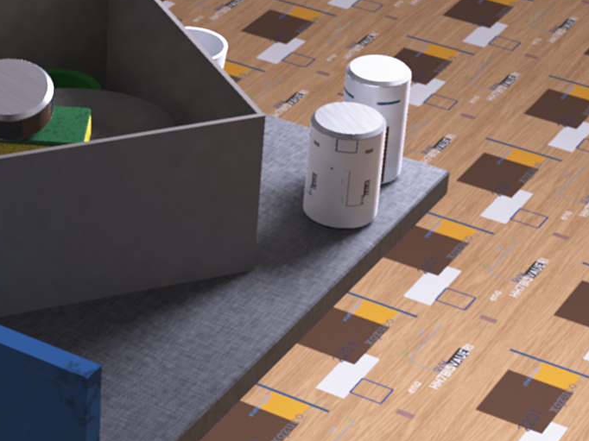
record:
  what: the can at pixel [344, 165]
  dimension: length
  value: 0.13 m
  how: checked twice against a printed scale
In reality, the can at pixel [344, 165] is 0.07 m wide.
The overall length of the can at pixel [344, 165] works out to 0.13 m.
